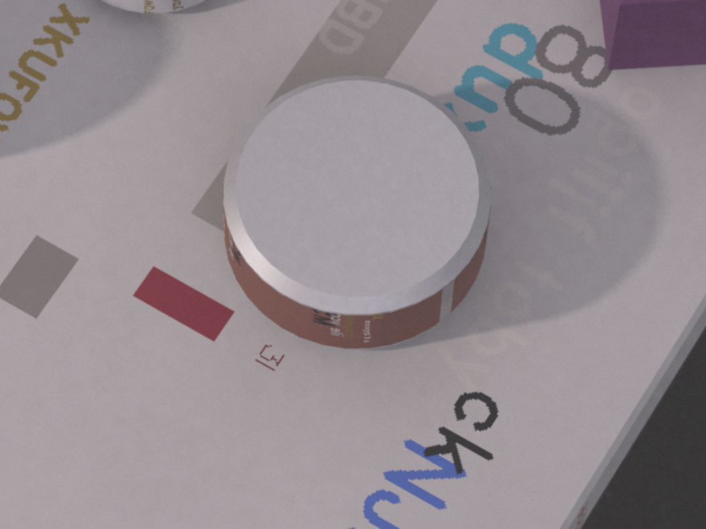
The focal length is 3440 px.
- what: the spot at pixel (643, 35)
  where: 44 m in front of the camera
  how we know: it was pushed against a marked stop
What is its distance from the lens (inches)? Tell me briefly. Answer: That 44 m doesn't fit this picture. I'd estimate 44.4in.
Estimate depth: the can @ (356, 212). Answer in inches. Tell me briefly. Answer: The depth is 42.7in.
